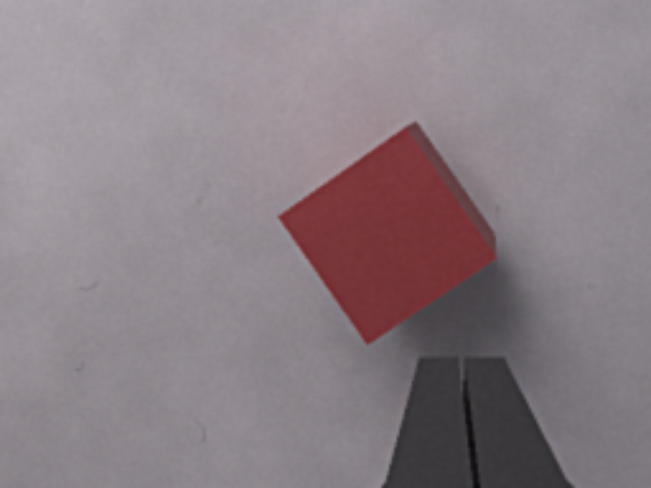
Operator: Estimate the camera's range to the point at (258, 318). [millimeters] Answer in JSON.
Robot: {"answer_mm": 295}
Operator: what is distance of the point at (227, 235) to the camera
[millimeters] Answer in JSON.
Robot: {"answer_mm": 292}
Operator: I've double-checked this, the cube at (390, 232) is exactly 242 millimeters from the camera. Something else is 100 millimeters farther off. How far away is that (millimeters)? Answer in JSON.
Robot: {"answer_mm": 342}
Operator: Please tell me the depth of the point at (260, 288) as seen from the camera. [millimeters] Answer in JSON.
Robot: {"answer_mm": 294}
